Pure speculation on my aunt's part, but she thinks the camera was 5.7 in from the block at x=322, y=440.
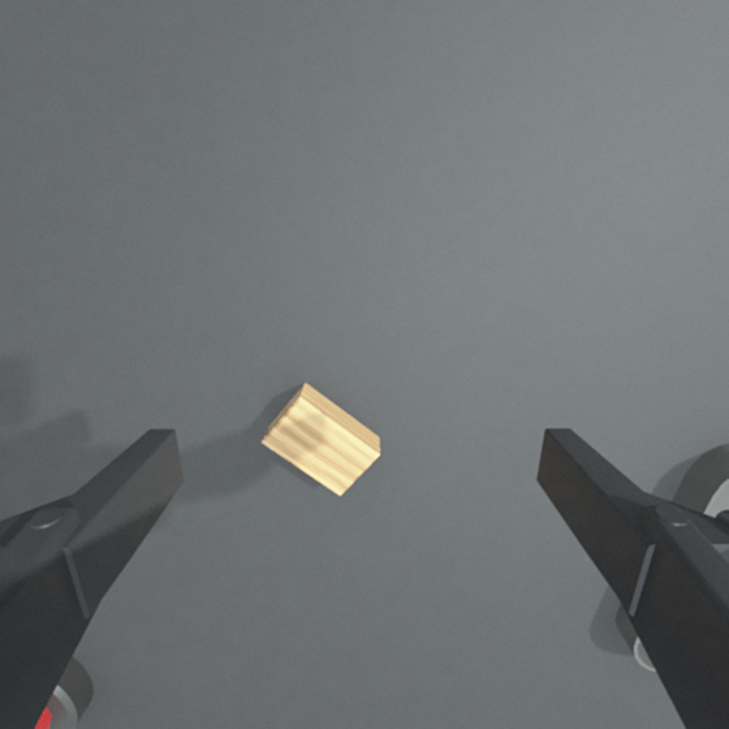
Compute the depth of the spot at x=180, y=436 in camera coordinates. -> 8.7 in.
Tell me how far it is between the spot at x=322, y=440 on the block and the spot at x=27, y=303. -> 6.2 in.
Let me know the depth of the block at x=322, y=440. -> 7.8 in.
